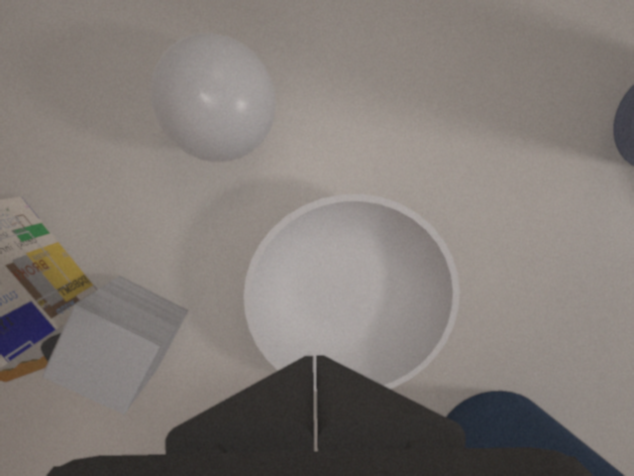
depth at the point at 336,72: 16.6 cm
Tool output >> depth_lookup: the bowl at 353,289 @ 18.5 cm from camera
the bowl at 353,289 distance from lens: 18.5 cm
